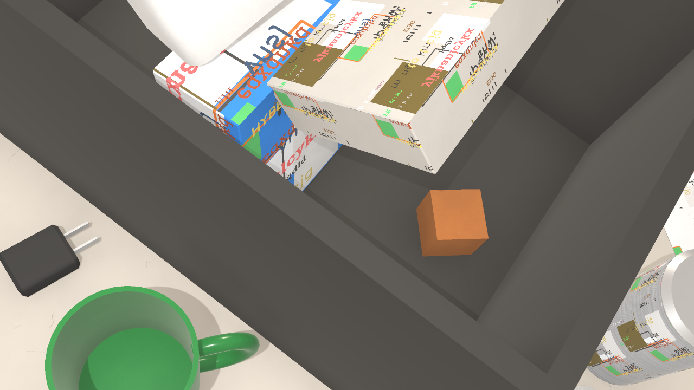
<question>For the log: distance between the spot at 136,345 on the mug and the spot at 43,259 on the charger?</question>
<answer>about 8 centimeters</answer>
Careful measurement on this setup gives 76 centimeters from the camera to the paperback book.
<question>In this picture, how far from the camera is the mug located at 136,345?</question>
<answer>about 48 centimeters</answer>
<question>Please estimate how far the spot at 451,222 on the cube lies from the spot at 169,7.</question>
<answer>about 25 centimeters</answer>
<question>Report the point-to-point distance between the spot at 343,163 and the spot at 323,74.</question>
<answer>about 19 centimeters</answer>
